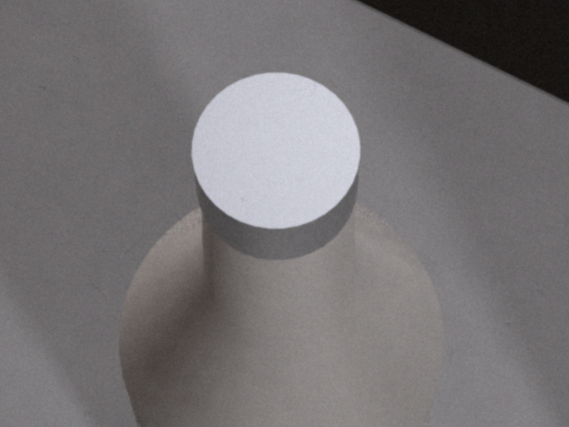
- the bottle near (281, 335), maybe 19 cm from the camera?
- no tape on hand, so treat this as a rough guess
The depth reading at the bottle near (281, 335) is 40 cm.
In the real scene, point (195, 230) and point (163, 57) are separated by 26 cm, point to point.
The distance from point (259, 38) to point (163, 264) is 26 cm.
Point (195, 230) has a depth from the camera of 42 cm.
